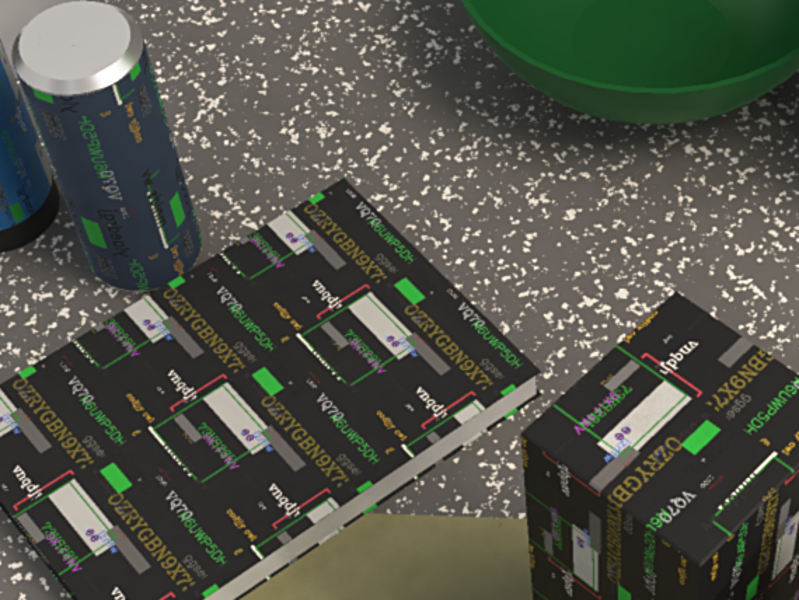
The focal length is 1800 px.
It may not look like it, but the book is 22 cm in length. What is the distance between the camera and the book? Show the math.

Actual size ≈ 22.0 cm (as stated)
Edge pixels: (33, 548), (439, 272)
Apparent size = √((439 - 33)² + (548 - 272)²) = 491 px
Distance = focal length · actual size / apparent size = 1800 · 22.0 / 491 = 80.7 cm
